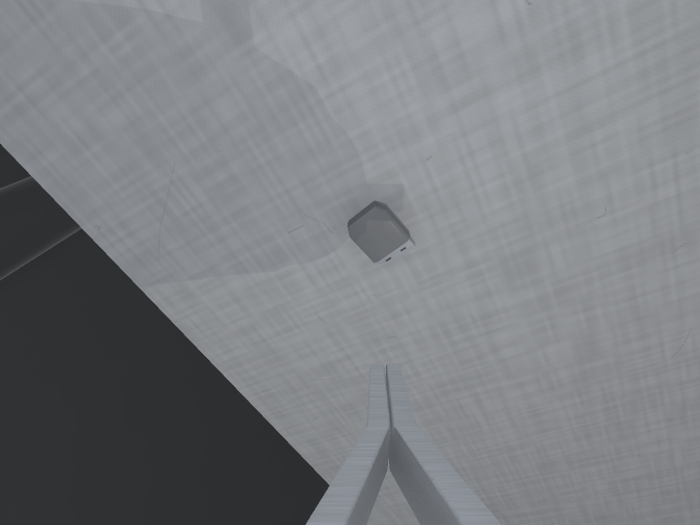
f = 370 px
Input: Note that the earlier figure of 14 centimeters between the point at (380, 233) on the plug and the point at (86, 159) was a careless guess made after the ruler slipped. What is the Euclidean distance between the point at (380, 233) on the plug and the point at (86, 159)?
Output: It comes to 18.2 centimeters.
